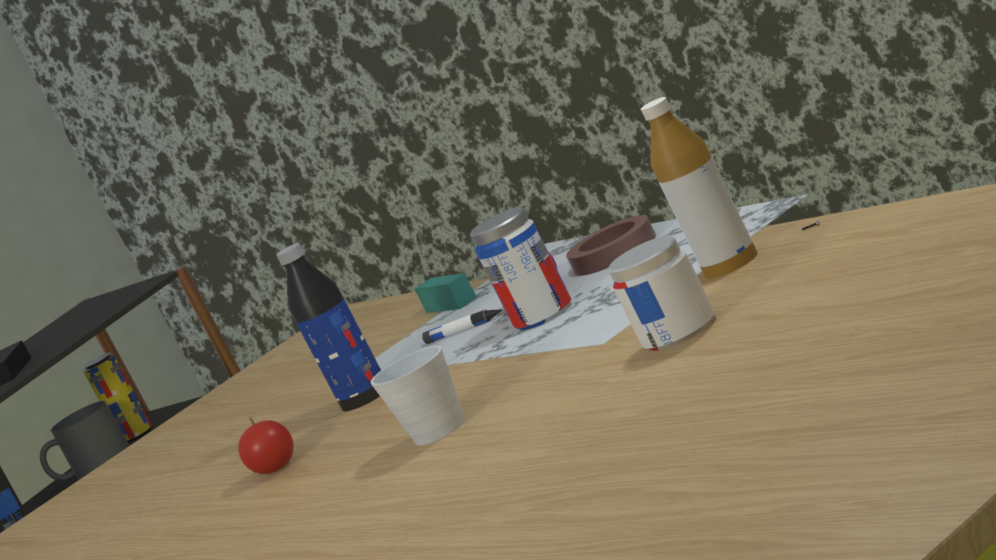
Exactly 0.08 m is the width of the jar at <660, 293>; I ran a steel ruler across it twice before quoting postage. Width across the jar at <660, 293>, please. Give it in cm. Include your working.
Physical size ≈ 8.0 cm (as stated)
So the width is 8.0 cm.
